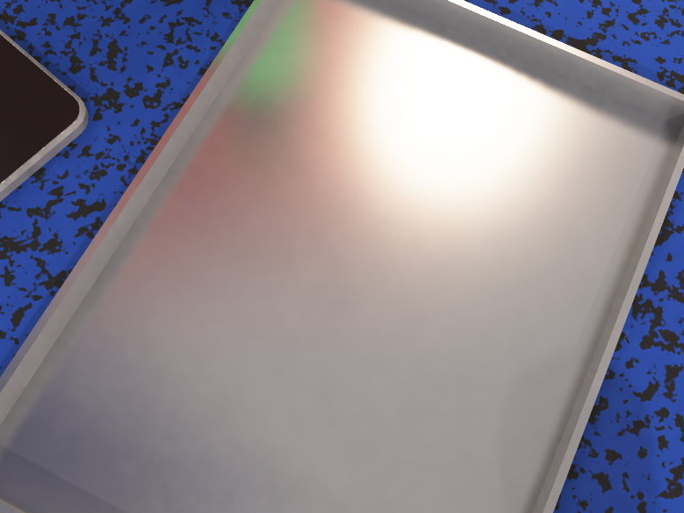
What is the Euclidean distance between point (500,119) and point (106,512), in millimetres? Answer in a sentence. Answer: My estimate is 216 millimeters.
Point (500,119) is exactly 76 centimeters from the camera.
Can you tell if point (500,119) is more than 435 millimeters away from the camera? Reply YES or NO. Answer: YES
